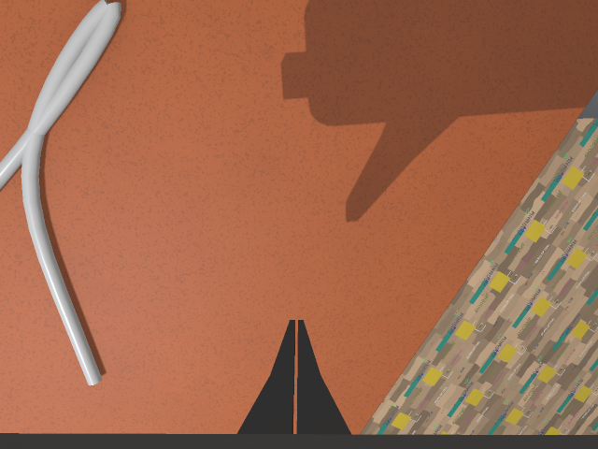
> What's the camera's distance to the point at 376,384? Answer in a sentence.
The z-distance from the camera to the point at 376,384 is 9.3 inches.
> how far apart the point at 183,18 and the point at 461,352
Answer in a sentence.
Between the point at 183,18 and the point at 461,352, the distance is 43.7 inches.
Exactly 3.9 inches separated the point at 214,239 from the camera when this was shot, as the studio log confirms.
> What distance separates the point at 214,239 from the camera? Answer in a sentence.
The range from the camera to the point at 214,239 is 3.9 inches.
